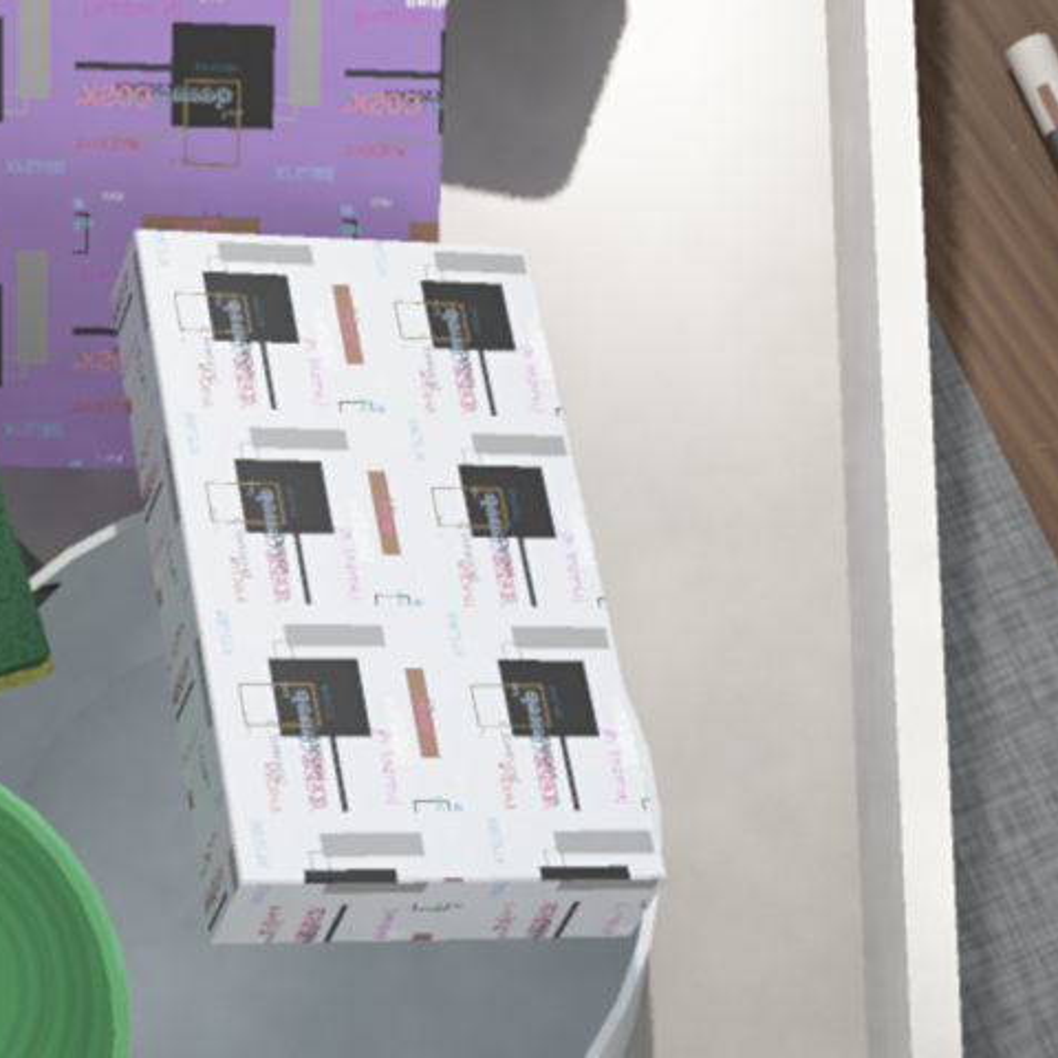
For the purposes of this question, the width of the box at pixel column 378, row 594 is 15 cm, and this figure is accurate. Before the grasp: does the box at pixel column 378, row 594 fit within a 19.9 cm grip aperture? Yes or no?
yes

